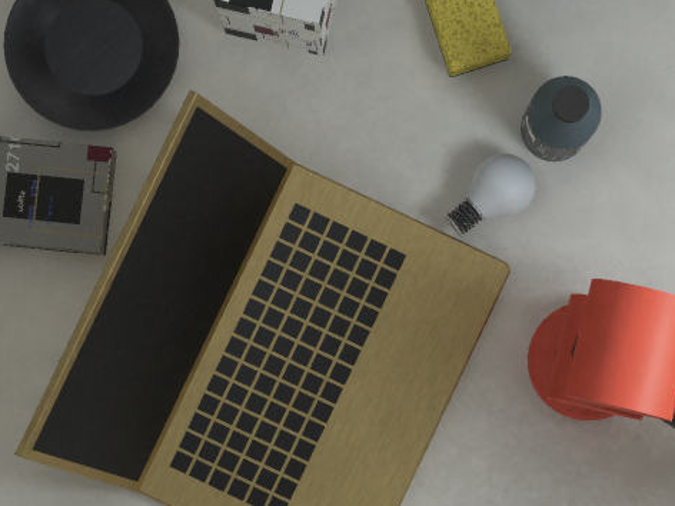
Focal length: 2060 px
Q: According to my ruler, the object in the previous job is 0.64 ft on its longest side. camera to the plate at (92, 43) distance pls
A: Close to 6.2 ft.
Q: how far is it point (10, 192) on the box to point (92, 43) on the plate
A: Roughly 0.5 ft in a straight line.
